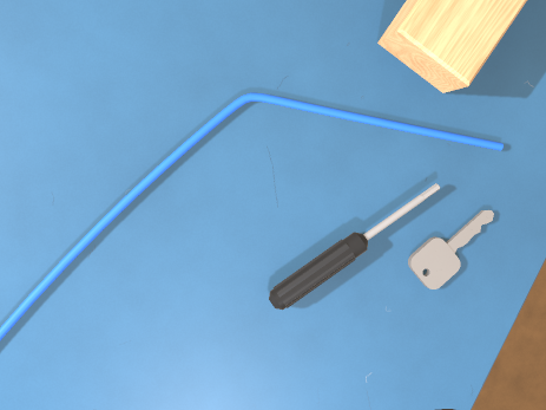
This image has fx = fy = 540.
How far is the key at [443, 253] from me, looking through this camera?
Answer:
The key at [443, 253] has a depth from the camera of 281 mm.
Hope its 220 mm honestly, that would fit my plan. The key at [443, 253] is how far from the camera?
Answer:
The range from the camera to the key at [443, 253] is 281 mm.
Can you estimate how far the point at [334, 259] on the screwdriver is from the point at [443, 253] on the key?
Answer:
In the real scene, the point at [443, 253] on the key and the point at [334, 259] on the screwdriver are separated by 60 mm, point to point.
